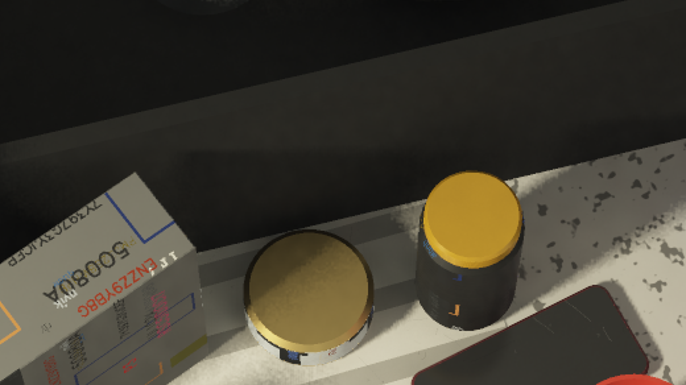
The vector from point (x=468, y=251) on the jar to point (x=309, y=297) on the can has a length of 0.14 m.
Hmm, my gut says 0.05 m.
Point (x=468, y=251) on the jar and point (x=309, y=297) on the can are 0.14 m apart.
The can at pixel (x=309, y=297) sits 1.97 m from the camera.
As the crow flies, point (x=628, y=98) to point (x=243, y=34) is 0.28 m.
